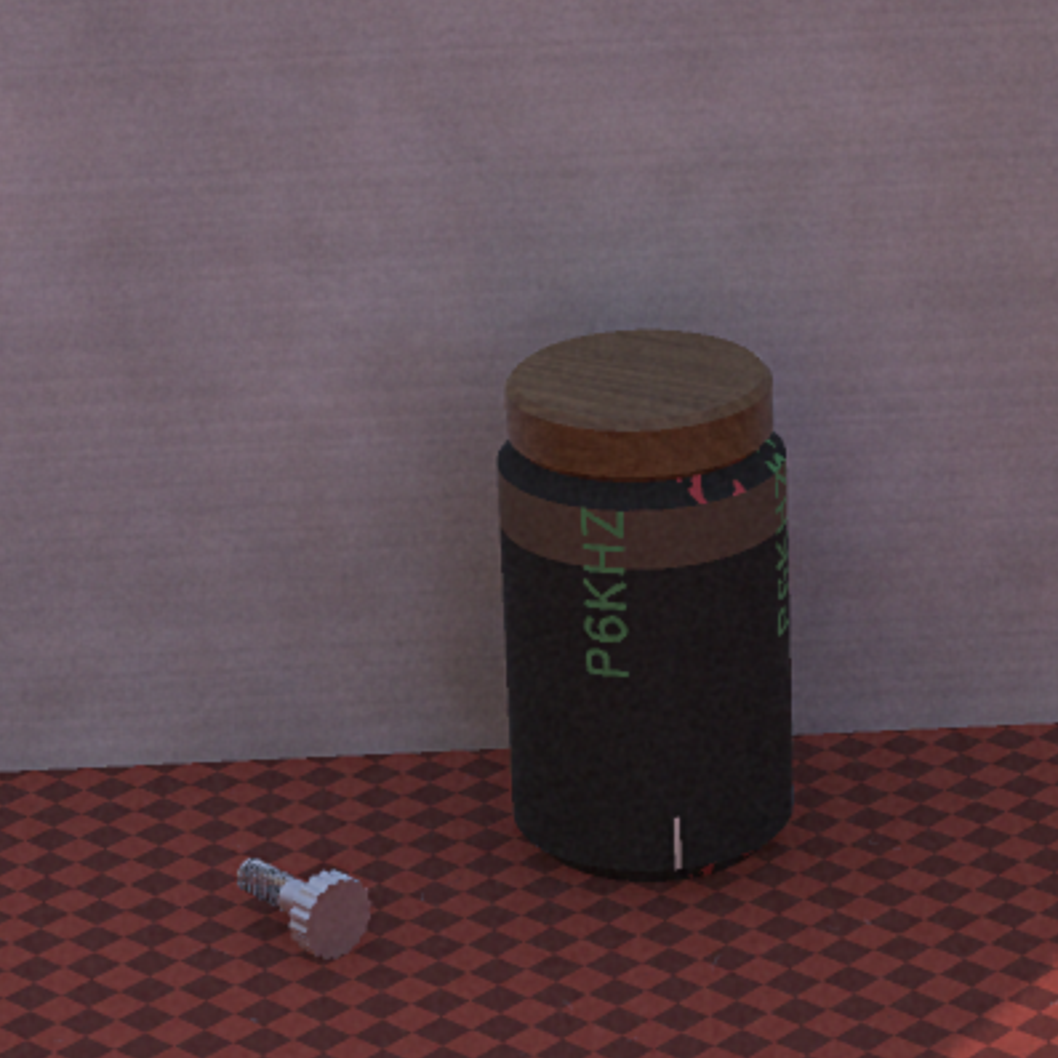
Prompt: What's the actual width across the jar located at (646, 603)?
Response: Roughly 0.064 m.

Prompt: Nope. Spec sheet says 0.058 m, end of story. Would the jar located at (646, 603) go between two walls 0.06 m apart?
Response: yep

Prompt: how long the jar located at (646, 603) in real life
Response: 0.114 m end to end.

